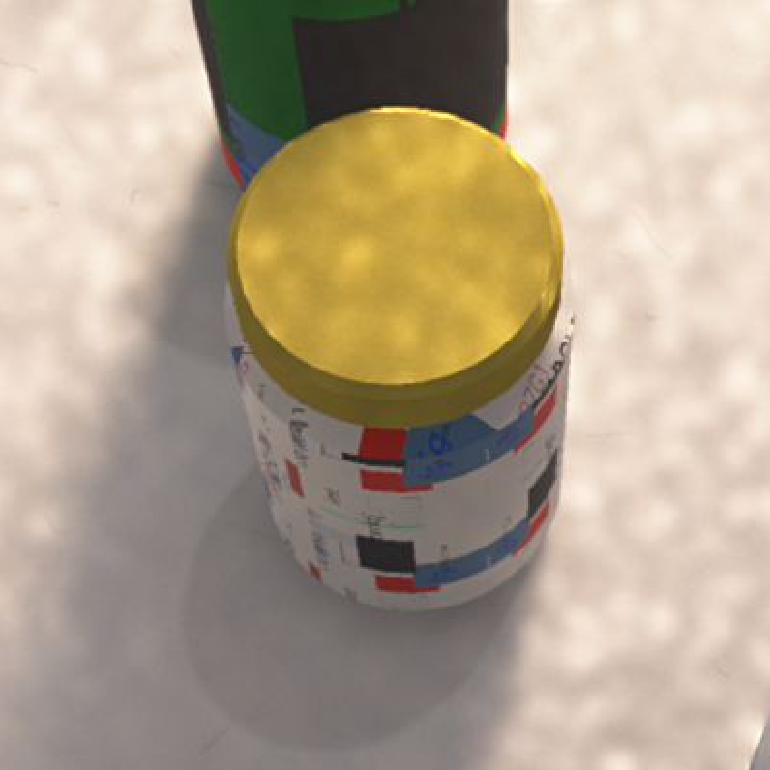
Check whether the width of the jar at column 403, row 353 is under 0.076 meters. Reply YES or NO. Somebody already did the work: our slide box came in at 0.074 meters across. YES
